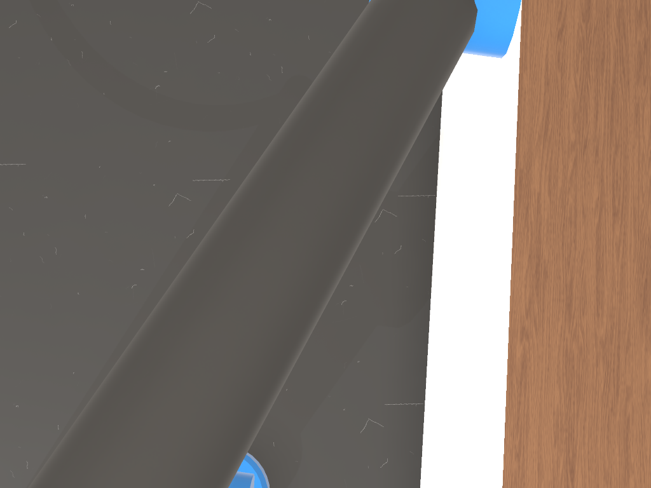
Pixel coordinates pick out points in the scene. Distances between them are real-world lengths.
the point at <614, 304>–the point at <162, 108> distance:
1013 millimetres
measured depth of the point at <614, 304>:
1575 millimetres
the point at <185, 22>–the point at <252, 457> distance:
394 millimetres
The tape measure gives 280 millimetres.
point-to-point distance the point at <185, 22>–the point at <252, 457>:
280 millimetres
